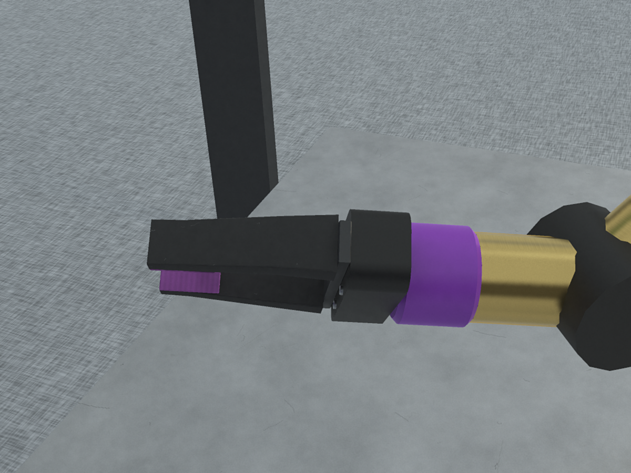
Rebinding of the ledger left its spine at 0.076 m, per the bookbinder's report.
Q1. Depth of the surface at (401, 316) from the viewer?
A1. 0.408 m

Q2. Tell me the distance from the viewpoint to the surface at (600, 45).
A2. 3.103 m

